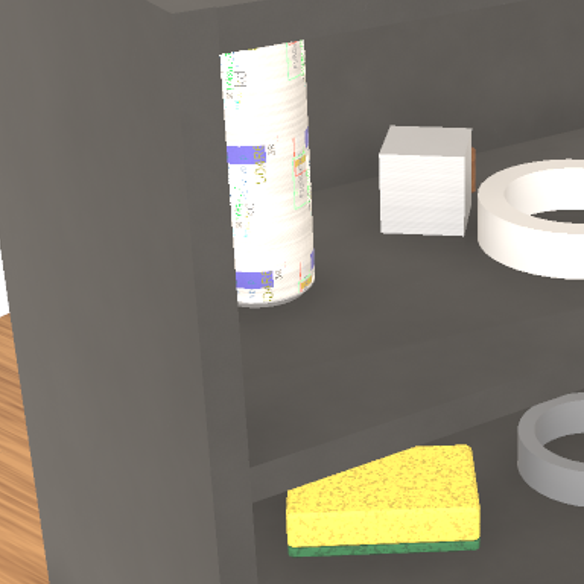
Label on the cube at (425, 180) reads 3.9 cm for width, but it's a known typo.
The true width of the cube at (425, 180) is 4.6 cm.
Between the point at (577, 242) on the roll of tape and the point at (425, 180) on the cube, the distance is 9.3 cm.
